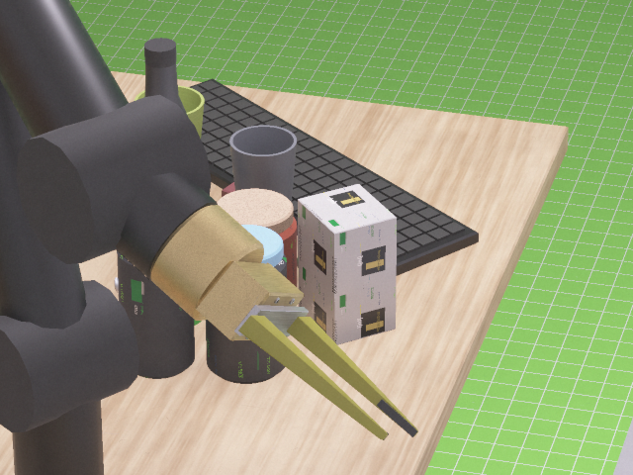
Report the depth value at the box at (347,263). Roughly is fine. 2.9 m, roughly.
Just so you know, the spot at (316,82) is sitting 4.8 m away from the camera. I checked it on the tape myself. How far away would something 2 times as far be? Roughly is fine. That would be 9.6 m.
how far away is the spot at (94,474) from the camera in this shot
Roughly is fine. 2.6 m from the camera.
